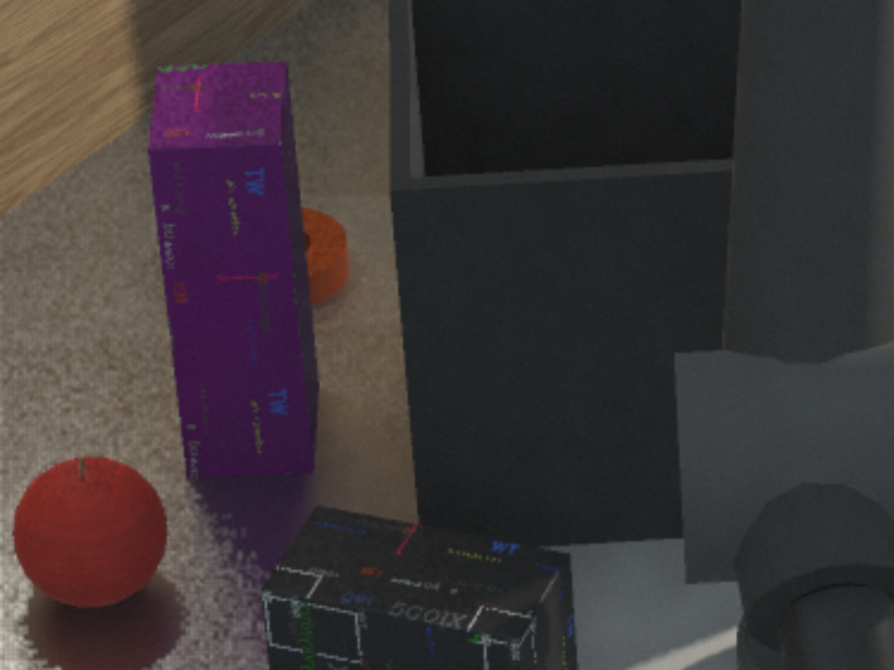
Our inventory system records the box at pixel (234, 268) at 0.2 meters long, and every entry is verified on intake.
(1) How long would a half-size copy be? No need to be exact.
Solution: That would be 0.1 meters.
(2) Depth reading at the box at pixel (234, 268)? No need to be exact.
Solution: Depth: 2.4 meters.
